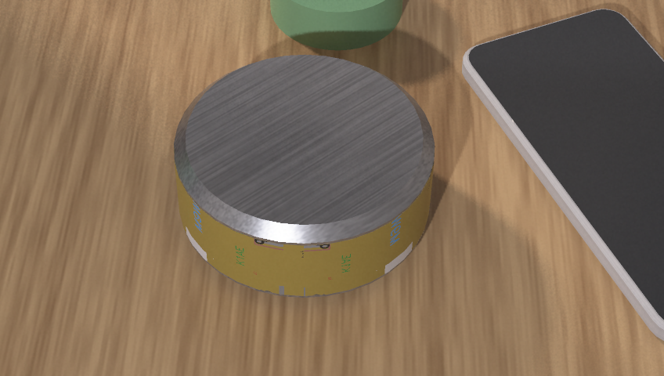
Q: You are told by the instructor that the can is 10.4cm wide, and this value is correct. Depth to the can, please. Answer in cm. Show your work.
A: True size: about 10.4 cm (your figure)
Endpoints: (175, 176), (432, 176)
Apparent size = 432 - 175 = 257 px
Focal length: about 1370 px
Depth = focal length * true size / apparent size = 1370 * 10.4 / 257 = 55.4 cm
